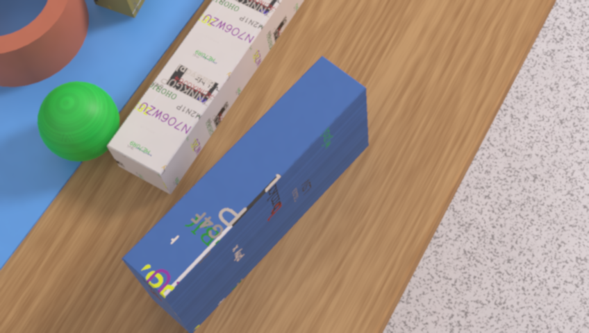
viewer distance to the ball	66.1 centimetres
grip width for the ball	5.3 centimetres
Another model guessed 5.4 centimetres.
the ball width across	5.3 centimetres
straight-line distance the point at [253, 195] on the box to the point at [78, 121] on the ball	14.8 centimetres
